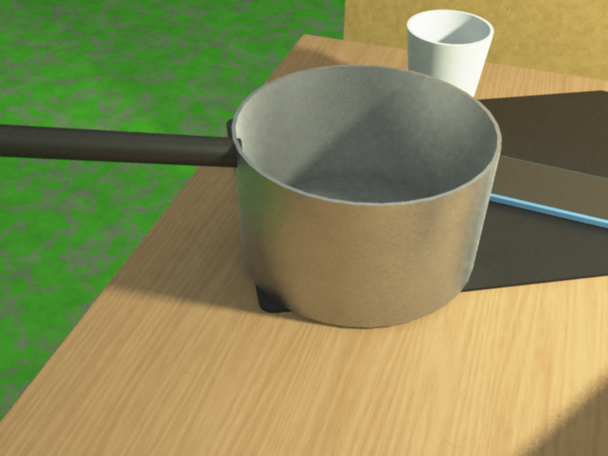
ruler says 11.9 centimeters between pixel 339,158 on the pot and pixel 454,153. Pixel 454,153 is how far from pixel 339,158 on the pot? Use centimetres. 11.9
